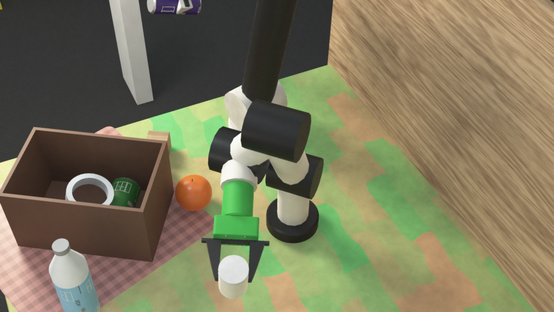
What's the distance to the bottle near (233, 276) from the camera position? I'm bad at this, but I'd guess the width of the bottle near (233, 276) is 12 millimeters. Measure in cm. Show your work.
True size ≈ 4.9 cm
Edges: (218, 277), (248, 277)
Size in the image = 248 − 218 = 30 px
Focal length ≈ 700 px
Depth = focal length × true size ÷ size in the image = 700 × 4.9 ÷ 30 = 114.3 cm
